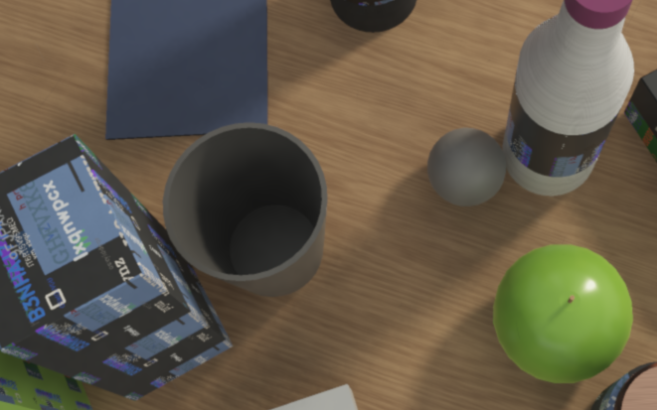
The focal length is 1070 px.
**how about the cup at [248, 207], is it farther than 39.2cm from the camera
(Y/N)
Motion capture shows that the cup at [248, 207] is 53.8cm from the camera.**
Y.

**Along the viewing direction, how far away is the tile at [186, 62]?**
Approx. 57.1cm.

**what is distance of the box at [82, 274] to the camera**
Approx. 37cm.

